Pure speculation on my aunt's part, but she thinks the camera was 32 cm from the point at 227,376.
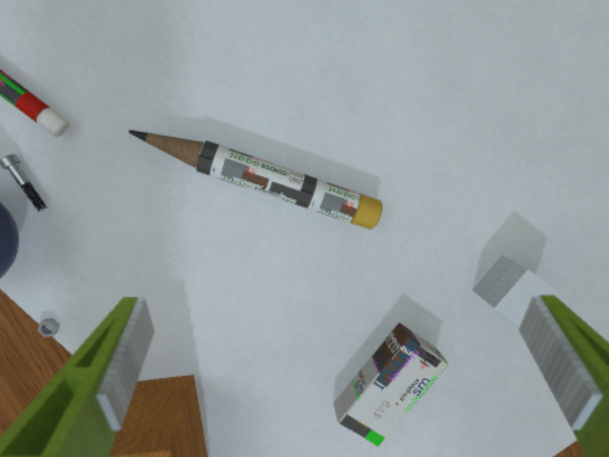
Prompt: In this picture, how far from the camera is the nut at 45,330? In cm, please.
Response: 25.8

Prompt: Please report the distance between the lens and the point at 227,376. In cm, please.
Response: 27.6

